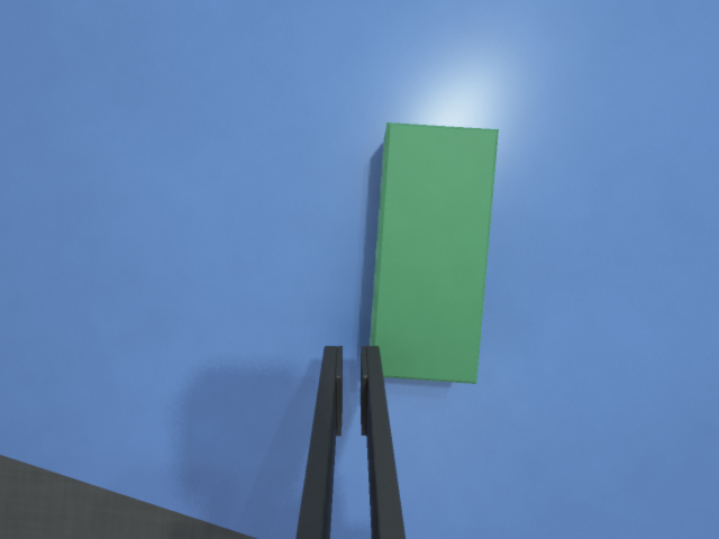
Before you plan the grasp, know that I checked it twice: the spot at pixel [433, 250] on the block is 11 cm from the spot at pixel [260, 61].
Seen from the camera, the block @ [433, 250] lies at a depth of 12 cm.
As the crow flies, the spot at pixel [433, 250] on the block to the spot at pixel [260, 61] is 11 cm.
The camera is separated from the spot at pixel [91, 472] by 15 cm.
